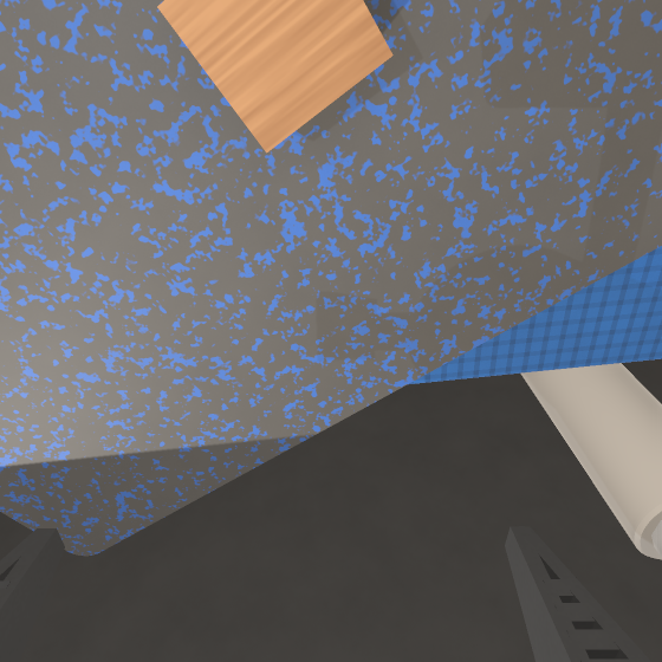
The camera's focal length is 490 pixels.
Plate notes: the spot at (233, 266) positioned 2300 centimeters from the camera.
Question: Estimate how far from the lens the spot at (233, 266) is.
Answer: Roughly 26.2 centimeters. The 2300 centimeters figure must have the wrong number or unit.

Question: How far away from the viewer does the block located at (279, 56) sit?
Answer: 16.5 centimeters

